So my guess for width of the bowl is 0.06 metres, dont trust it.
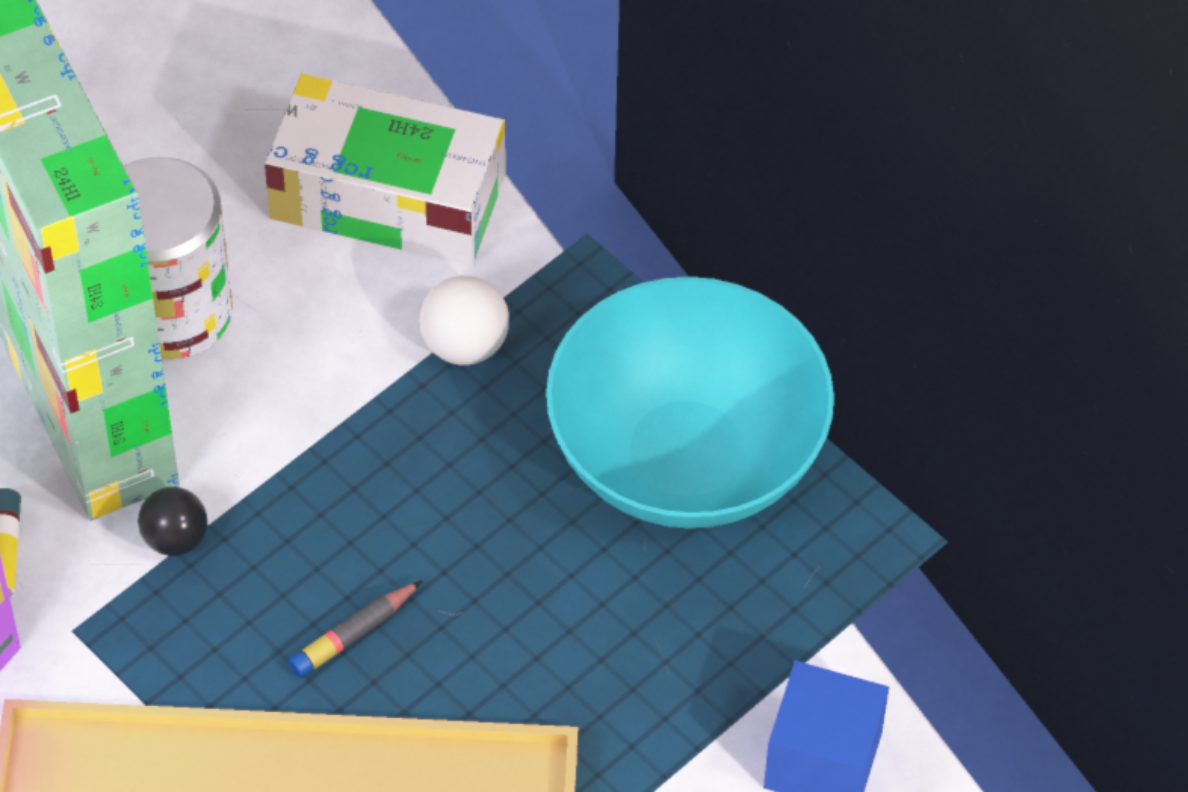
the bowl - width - 0.15 metres.
